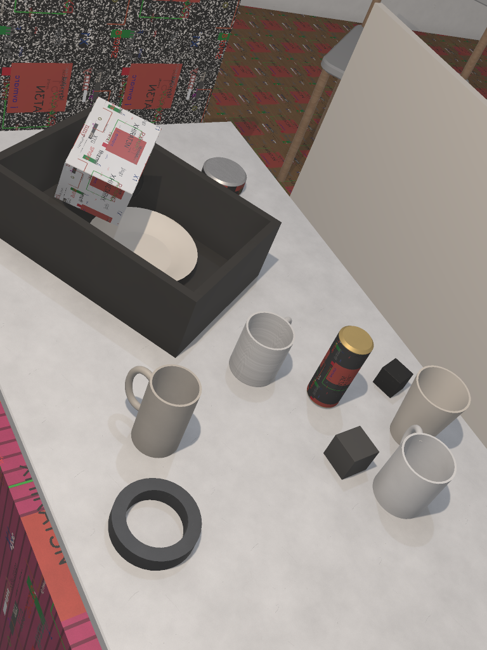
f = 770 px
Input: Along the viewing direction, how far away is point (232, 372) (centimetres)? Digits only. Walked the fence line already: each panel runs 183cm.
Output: 114.6
